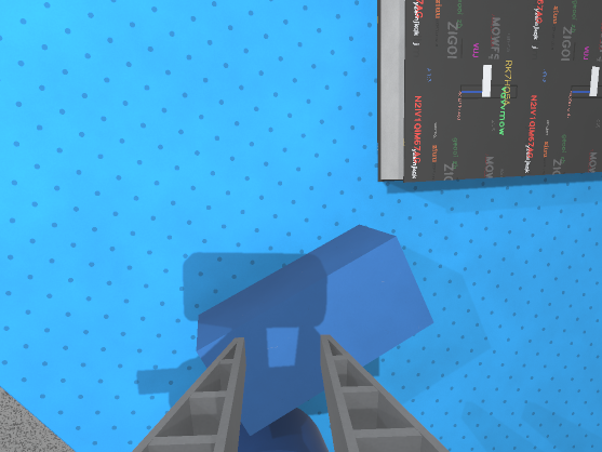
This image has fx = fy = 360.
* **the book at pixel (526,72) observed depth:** 8.8 in
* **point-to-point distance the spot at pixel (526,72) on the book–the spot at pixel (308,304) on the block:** 7.4 in
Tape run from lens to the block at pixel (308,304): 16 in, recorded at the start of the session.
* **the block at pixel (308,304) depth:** 16 in
